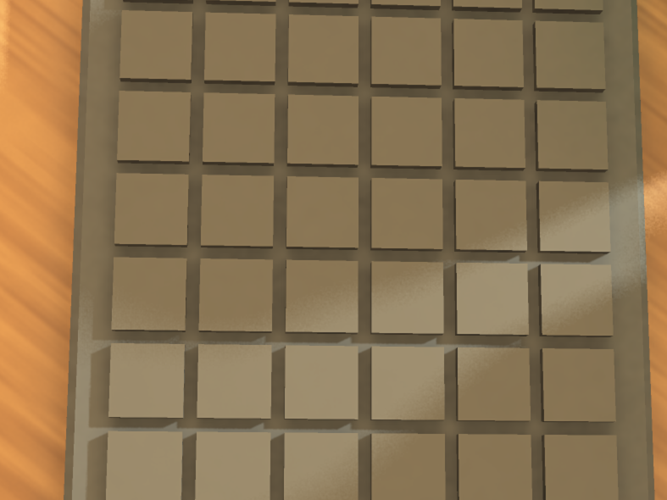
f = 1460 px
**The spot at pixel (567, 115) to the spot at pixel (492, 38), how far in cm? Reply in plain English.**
Looks like 2.5 cm.

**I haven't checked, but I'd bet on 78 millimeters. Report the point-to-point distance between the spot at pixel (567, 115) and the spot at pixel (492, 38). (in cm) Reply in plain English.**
Looks like 2.5 cm.

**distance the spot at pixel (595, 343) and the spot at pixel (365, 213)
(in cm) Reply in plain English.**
About 5.9 cm apart.

